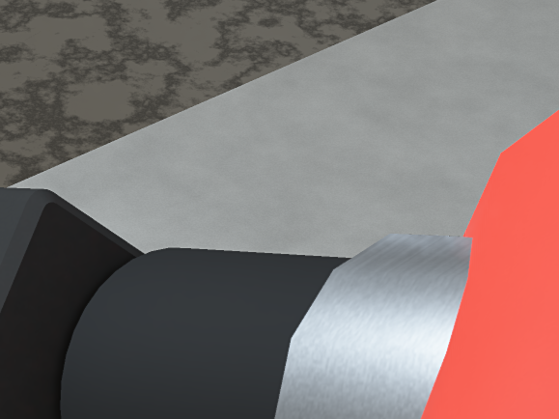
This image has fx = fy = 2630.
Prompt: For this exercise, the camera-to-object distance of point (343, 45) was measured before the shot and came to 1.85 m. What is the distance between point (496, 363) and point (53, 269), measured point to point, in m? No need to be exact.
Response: ~0.18 m

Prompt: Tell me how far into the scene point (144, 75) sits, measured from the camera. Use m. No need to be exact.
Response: ~3.41 m

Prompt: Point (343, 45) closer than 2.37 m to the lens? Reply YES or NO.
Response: YES

